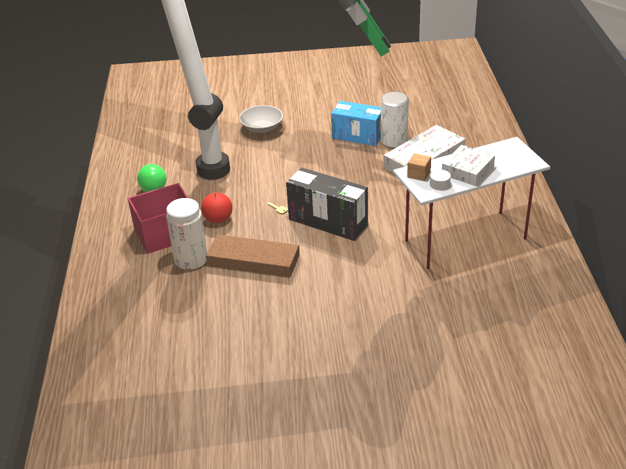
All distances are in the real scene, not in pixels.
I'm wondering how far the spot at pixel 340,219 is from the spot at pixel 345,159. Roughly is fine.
0.3 m.
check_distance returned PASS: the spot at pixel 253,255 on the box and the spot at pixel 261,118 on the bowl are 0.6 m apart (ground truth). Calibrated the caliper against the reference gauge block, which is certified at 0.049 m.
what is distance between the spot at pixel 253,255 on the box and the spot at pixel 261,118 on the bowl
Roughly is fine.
0.6 m.
